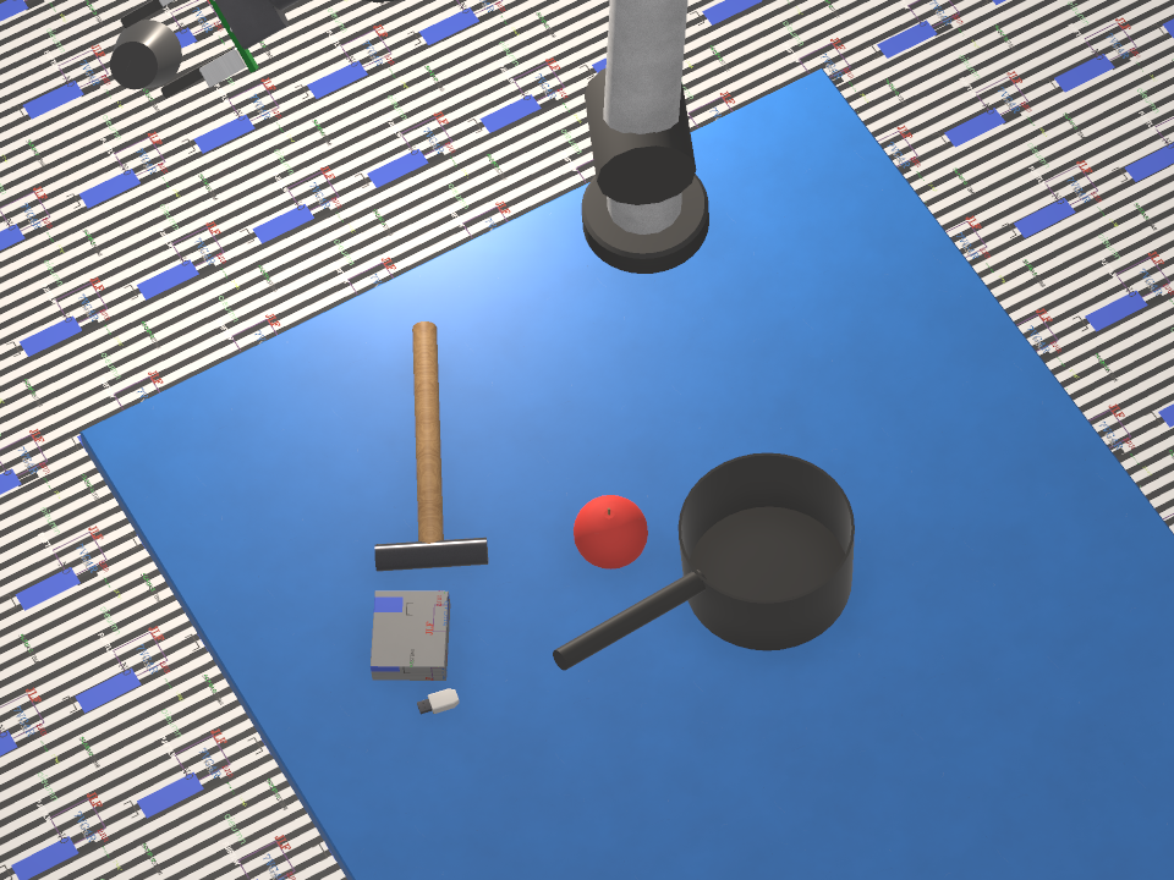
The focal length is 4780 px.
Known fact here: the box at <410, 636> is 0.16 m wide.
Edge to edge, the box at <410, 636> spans 0.16 m.
